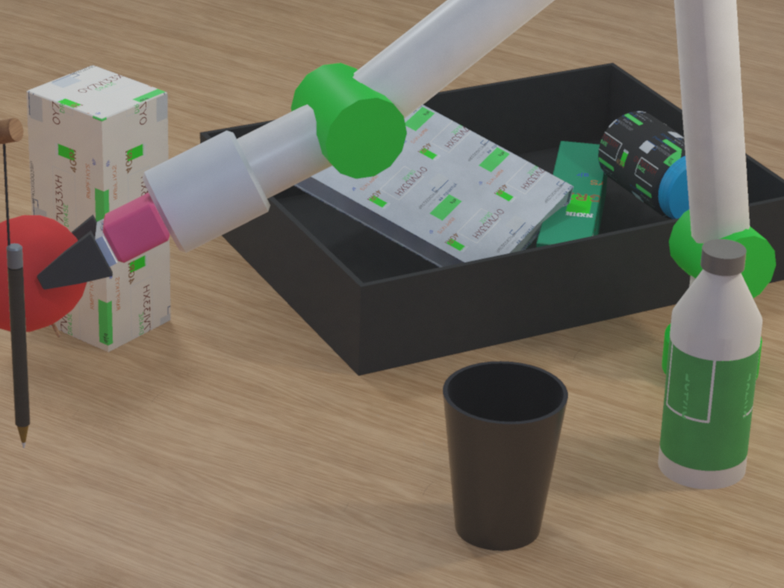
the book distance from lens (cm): 194
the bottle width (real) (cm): 6
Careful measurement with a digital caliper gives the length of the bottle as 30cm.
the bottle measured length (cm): 30
